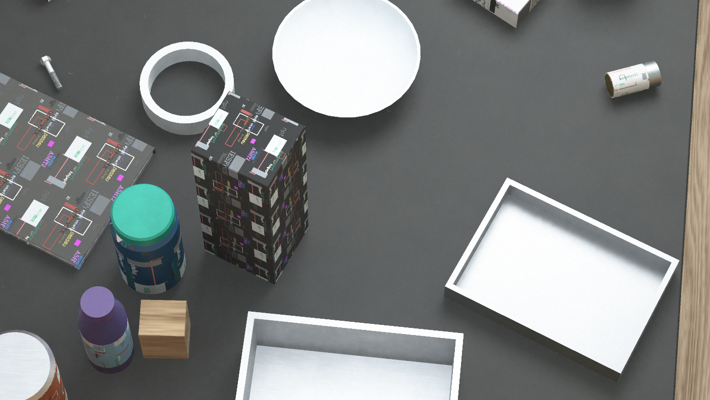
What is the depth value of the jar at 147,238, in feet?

The jar at 147,238 sits about 5.8ft away.

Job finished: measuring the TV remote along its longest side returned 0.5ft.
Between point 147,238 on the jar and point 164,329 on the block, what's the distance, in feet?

Around 0.3ft.

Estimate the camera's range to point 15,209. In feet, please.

I'd say 6.3ft.

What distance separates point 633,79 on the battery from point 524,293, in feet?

Straight line: 0.8ft.

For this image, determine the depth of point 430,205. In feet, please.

The depth is 6.3ft.

